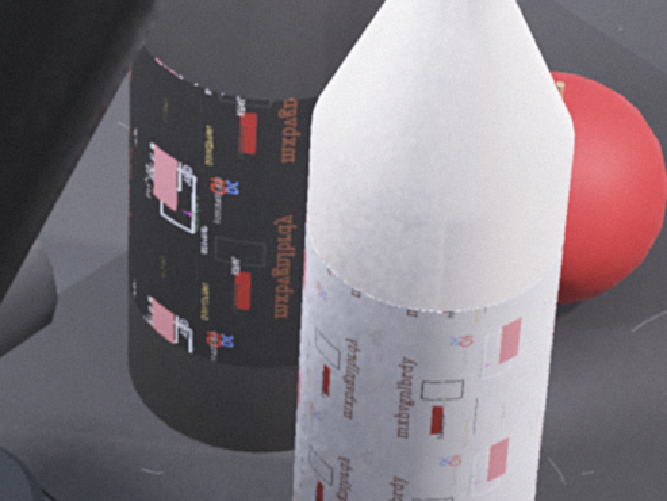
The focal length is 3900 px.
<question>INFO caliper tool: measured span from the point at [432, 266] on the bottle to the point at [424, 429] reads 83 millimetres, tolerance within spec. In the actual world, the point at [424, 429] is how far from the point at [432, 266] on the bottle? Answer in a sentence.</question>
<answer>You said it's 83 millimetres.</answer>
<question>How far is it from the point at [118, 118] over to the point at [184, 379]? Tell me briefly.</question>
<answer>Straight line: 202 millimetres.</answer>
